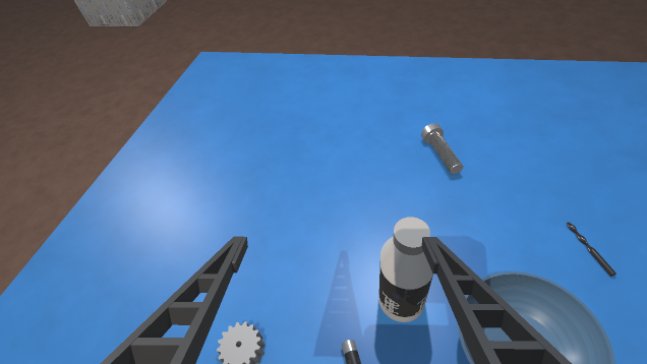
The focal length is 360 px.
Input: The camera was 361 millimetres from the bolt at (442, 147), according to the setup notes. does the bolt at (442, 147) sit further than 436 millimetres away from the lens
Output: Nope
